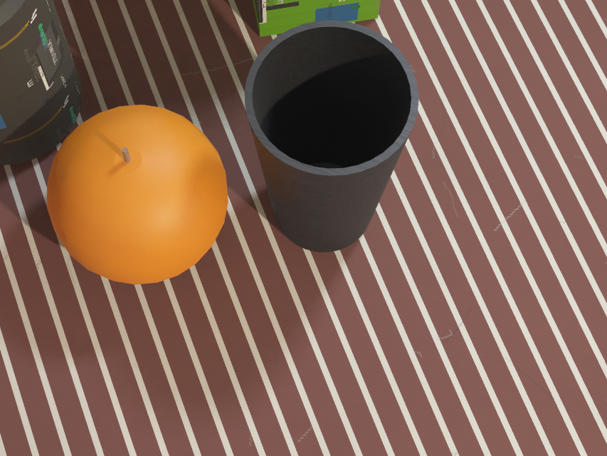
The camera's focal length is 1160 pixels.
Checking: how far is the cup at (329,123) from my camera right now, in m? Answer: 0.538m
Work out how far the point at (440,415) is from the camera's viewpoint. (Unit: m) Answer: 0.53m
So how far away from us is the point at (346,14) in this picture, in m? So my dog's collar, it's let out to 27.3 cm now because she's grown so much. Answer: 0.596m
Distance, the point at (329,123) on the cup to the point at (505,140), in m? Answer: 0.099m
